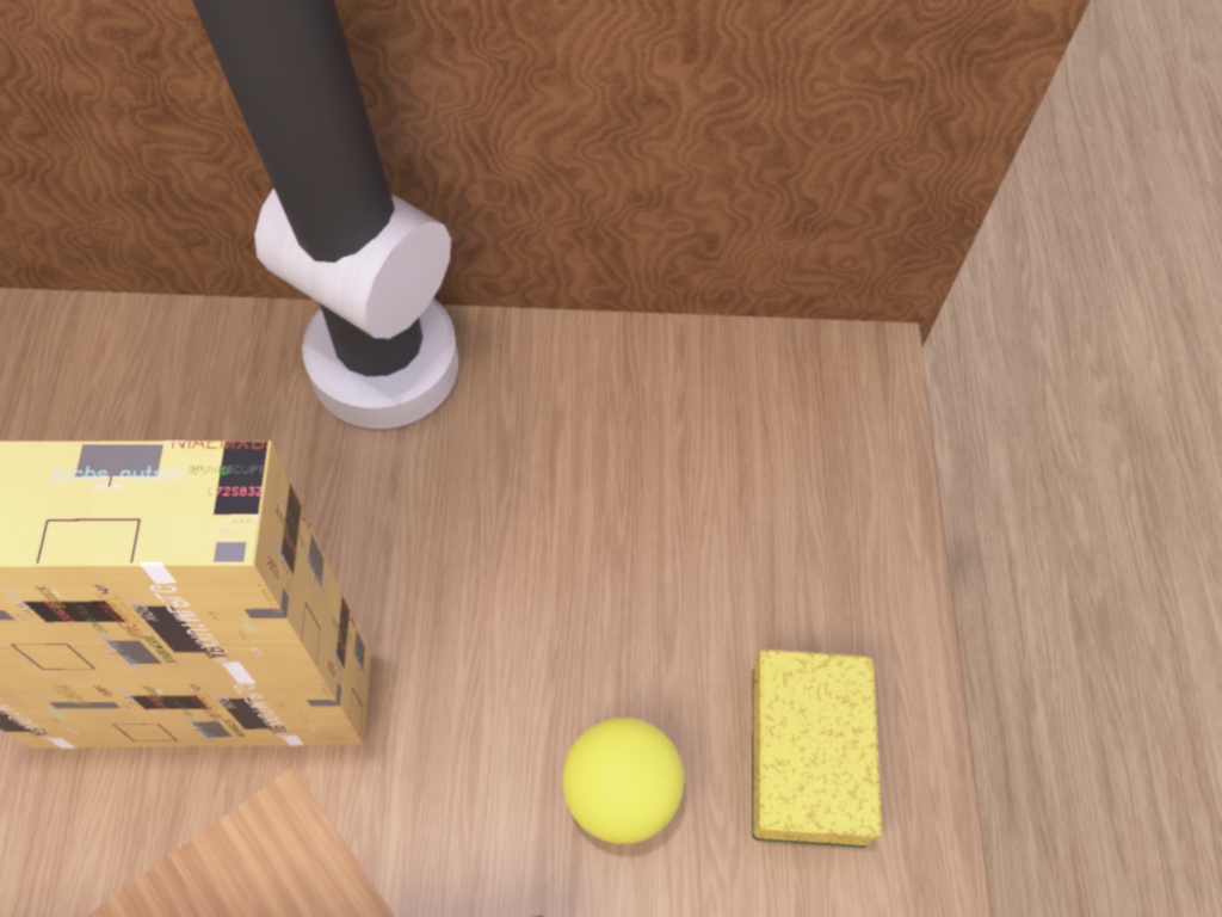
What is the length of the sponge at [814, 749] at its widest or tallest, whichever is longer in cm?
10.4
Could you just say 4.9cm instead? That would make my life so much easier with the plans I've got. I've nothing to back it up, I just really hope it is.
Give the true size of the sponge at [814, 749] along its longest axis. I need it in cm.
10.4
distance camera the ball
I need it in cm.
60.4
